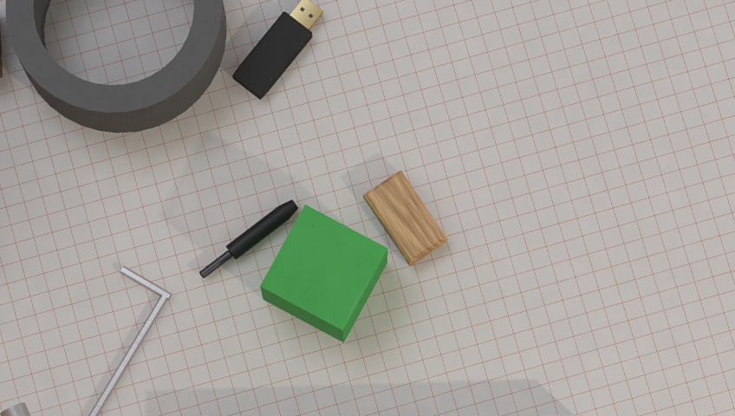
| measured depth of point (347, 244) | 1.39 m |
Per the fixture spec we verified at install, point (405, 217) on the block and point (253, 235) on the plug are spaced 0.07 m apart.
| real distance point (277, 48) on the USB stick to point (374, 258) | 0.12 m |
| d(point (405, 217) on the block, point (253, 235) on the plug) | 0.07 m |
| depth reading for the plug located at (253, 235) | 1.37 m |
